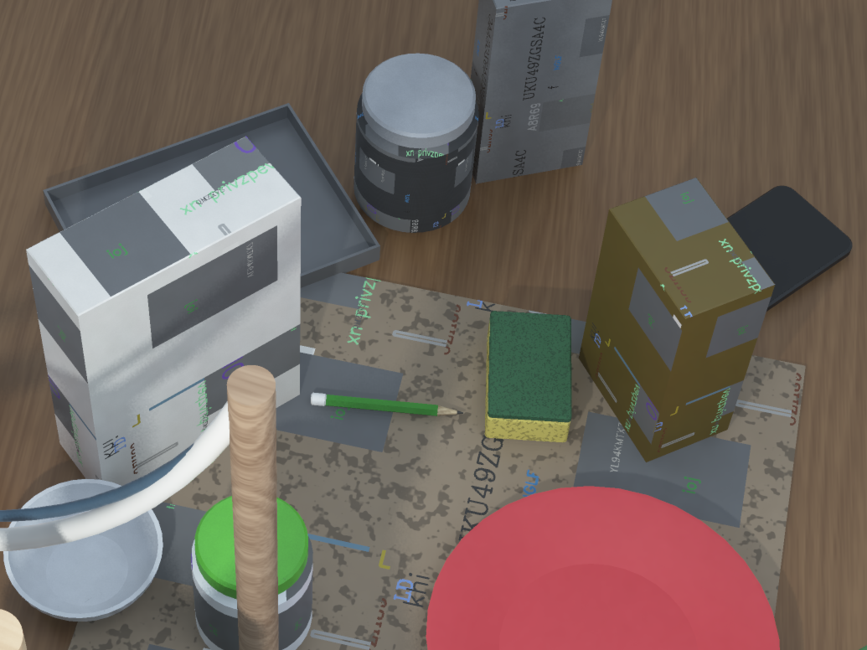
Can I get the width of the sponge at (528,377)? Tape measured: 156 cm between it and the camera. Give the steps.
Depth = 156.0 cm (given)
Edges: (486, 375), (570, 377)
Apparent size = sqrt((570 - 486)^2 + (377 - 375)^2) = 84 px
Focal length: about 2000 px
Real size = depth * apparent size / focal length = 156.0 * 84 / 2000 = 6.6 cm
